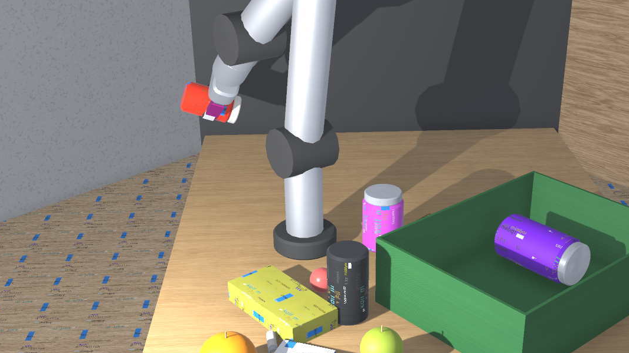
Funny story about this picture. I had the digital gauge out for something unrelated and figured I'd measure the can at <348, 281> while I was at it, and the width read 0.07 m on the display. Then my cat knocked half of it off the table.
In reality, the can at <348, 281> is 0.07 m wide.
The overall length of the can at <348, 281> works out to 0.15 m.
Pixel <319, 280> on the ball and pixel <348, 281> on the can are 0.12 m apart.
